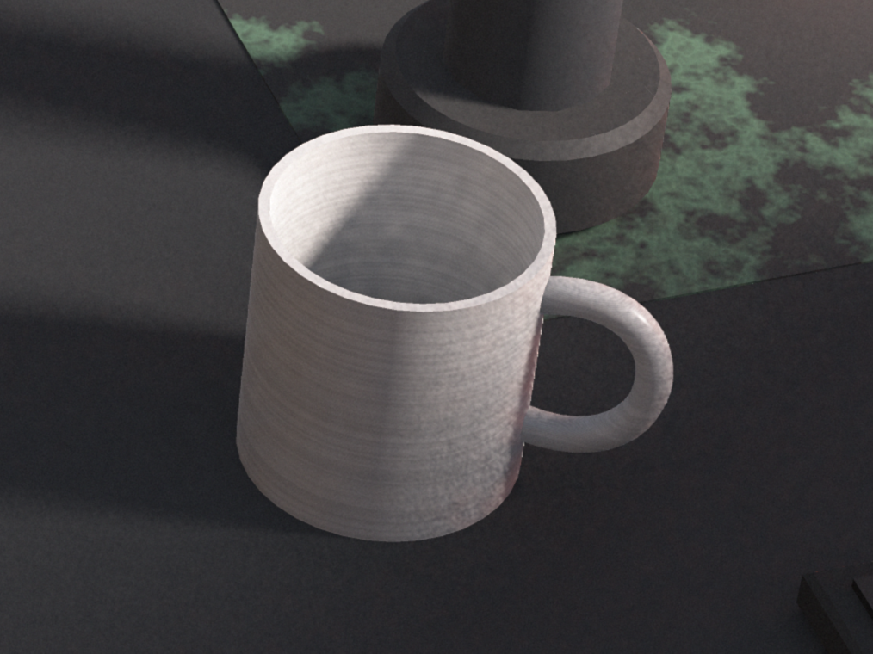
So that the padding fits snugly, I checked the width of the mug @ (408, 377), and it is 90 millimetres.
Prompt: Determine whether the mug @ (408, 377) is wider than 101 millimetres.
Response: no

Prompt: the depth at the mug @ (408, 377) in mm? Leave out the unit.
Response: 851

